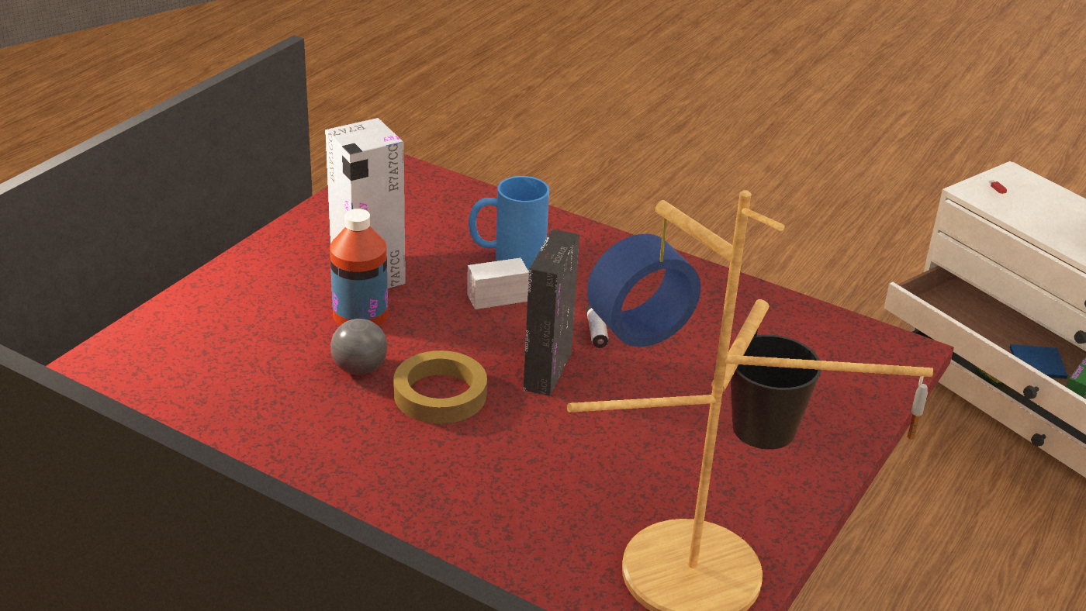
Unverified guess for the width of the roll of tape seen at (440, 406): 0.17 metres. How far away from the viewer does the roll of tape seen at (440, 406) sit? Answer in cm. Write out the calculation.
Actual size ≈ 10.6 cm
Edge pixels: (394, 387), (486, 387)
Size in pixels = 486 - 394 = 92 px
Focal length ≈ 1450 px
Depth = focal length · actual size / size in pixels = 1450 · 10.6 / 92 = 167.1 cm
